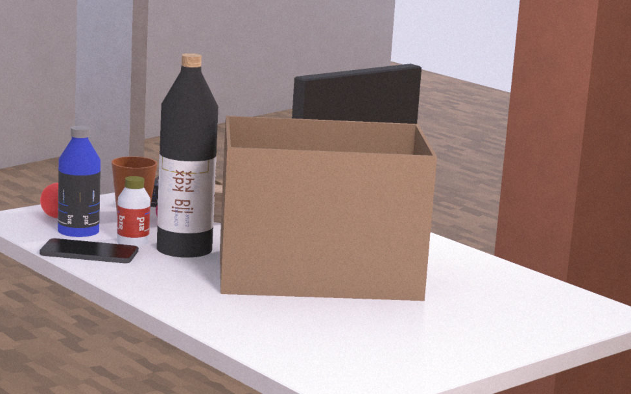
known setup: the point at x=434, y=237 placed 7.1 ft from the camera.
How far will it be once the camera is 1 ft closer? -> 6.1 ft
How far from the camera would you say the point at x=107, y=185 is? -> 12.8 ft
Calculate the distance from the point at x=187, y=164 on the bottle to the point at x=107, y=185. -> 6.5 ft
